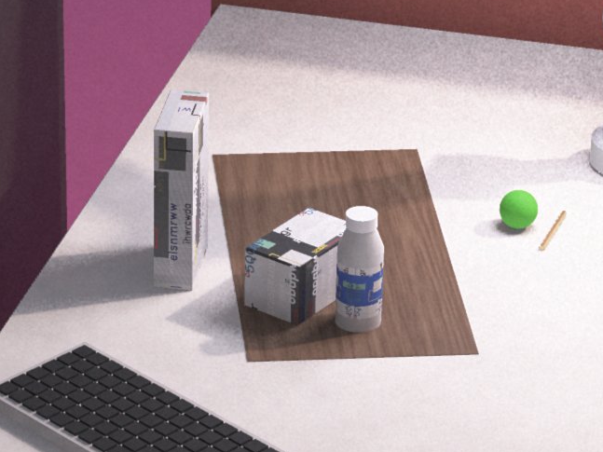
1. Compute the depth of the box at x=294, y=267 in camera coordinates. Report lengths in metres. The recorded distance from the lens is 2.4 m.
2.4 m.
